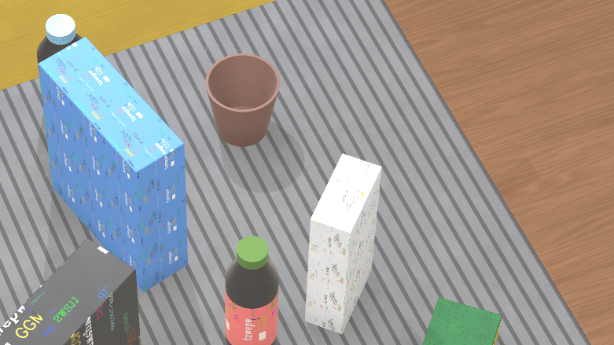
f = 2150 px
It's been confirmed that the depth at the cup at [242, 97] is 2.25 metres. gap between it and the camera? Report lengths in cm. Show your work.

Depth ≈ 225.0 cm (given)
There's nothing to calculate: the depth is 225.0 cm.
